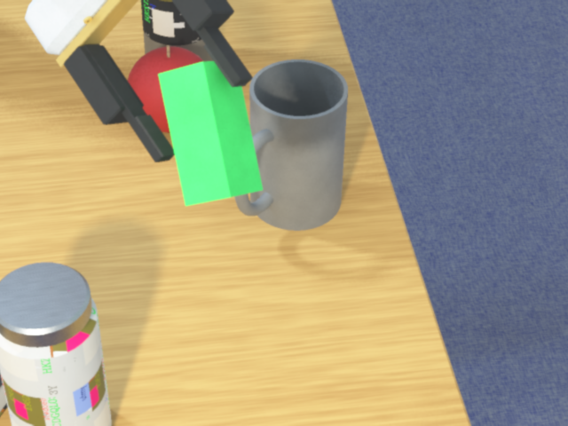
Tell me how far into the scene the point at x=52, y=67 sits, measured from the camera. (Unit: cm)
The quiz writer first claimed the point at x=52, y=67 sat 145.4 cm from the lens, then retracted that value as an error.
107.9 cm.

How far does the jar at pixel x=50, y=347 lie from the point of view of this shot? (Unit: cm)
69.5 cm.

